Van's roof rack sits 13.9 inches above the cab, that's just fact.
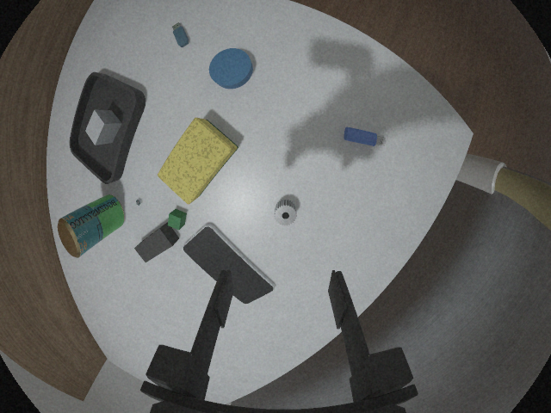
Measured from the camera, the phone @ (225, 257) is 11.3 inches away.
